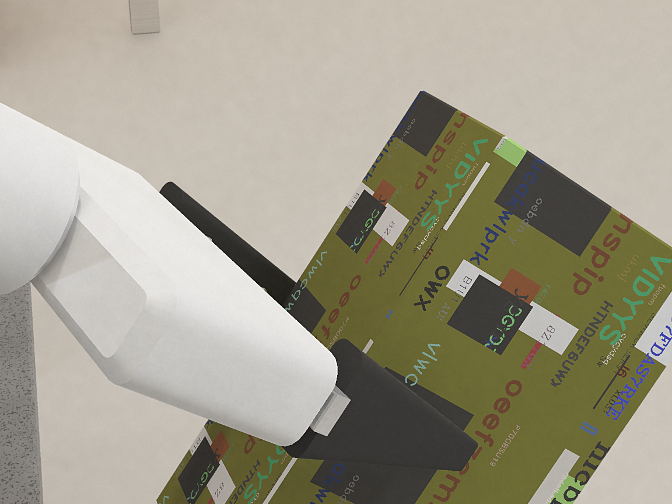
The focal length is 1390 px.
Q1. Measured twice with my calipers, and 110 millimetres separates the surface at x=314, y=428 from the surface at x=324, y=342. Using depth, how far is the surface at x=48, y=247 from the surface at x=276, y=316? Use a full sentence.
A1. In the real scene, the surface at x=48, y=247 and the surface at x=276, y=316 are separated by 74 millimetres, point to point.

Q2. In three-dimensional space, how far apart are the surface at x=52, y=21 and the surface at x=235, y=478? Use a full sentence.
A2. The surface at x=52, y=21 and the surface at x=235, y=478 are 3993 millimetres apart.

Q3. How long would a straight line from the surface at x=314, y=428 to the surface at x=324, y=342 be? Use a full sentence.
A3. Measured point to point, the surface at x=314, y=428 and the surface at x=324, y=342 are 110 millimetres apart.

